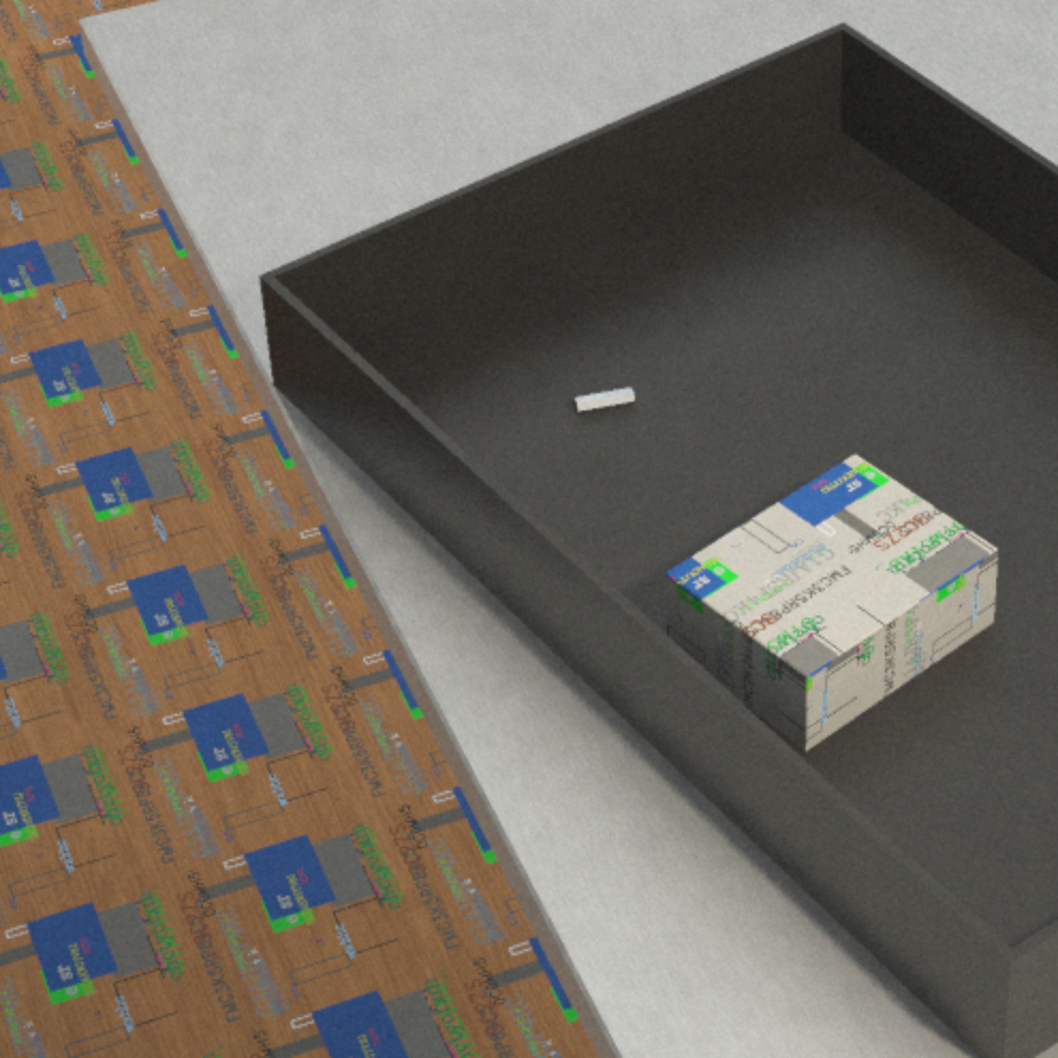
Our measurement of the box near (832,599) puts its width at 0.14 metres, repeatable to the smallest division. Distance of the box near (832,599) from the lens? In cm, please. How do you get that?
True span = 14.0 cm (your figure)
Opposite edges: (713, 677), (947, 516)
Apparent span = sqrt((947 - 713)^2 + (677 - 516)^2) = 284 px
Focal length ≈ 3180 px
Depth = focal length * true span / apparent span = 3180 * 14.0 / 284 = 156.8 cm
